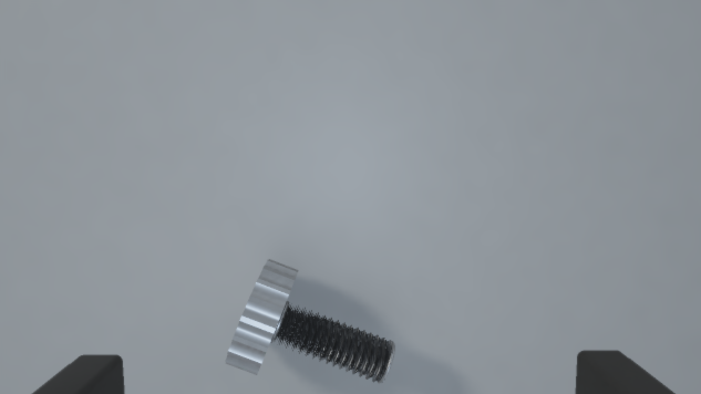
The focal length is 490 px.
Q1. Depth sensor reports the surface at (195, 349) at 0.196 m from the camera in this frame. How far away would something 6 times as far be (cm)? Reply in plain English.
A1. It works out to 117.6 cm.

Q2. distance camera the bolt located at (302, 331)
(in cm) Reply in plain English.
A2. It's 16.9 cm away.

